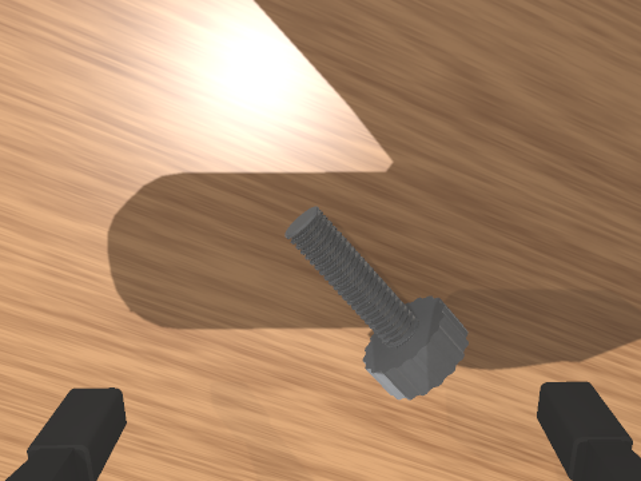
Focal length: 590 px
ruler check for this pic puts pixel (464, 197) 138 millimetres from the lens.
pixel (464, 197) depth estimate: 138 millimetres
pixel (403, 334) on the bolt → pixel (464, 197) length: 35 millimetres
